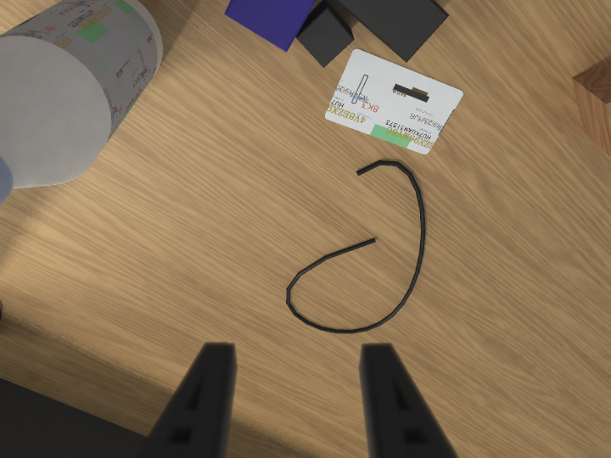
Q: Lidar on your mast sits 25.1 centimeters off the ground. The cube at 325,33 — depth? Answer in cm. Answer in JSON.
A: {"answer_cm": 29.2}
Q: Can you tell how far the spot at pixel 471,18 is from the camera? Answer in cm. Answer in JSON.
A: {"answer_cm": 31.2}
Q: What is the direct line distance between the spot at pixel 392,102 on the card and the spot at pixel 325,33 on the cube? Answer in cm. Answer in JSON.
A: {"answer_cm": 7.8}
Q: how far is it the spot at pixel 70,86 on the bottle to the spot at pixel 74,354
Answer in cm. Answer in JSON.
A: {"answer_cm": 39.2}
